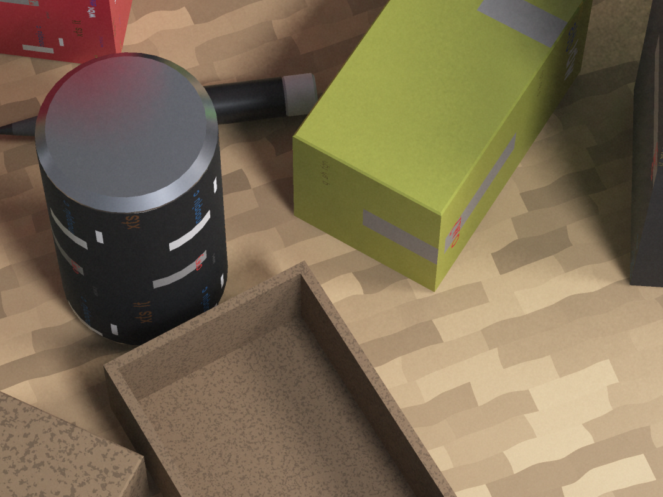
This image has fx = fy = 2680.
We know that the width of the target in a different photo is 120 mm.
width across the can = 65 mm
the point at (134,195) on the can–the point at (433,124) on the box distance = 136 mm
